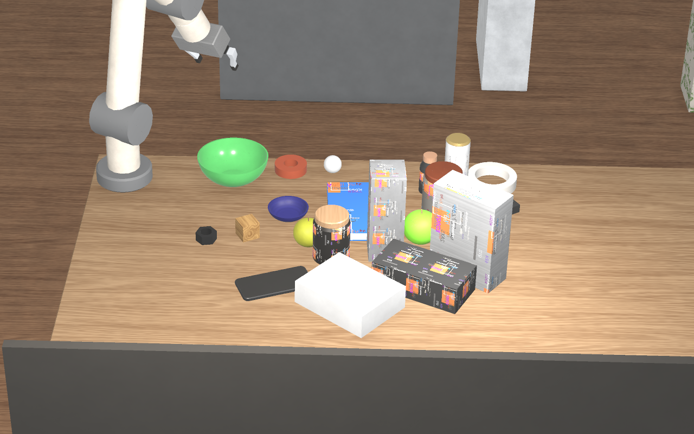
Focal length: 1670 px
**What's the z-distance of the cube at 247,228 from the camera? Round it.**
3.5 m

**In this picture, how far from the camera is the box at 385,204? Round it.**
3.4 m

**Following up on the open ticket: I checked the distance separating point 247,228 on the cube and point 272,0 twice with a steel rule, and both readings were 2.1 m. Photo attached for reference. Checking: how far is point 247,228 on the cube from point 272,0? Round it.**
2.1 m

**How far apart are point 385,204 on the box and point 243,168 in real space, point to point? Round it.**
0.5 m

